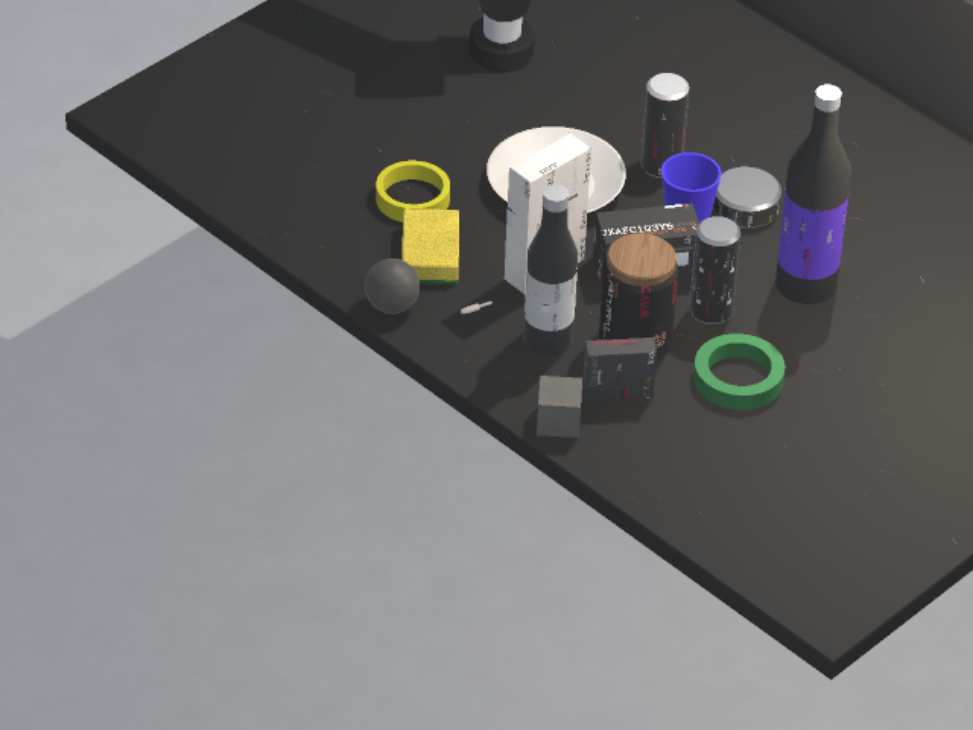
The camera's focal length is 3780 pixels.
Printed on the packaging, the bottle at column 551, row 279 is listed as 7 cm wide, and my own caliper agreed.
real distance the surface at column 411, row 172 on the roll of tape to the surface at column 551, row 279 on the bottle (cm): 45
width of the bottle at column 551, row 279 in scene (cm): 7
